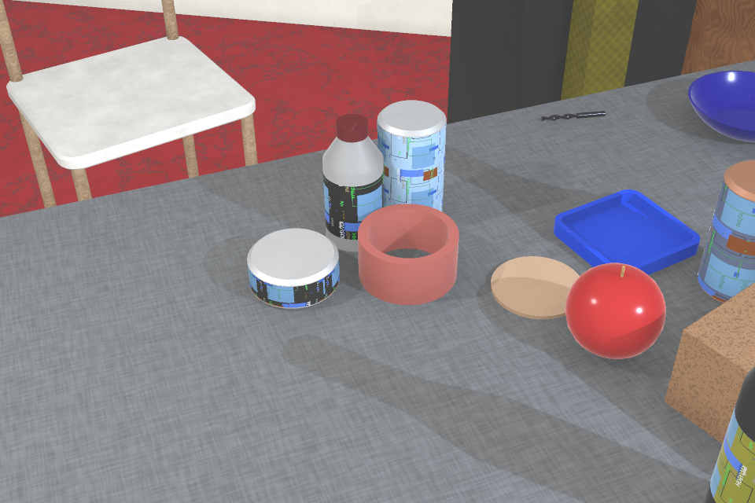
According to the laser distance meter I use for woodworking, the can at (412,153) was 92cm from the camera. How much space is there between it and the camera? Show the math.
Distance from the camera = 92.0 cm (from the question)
There's nothing to calculate: the depth is 92.0 cm.
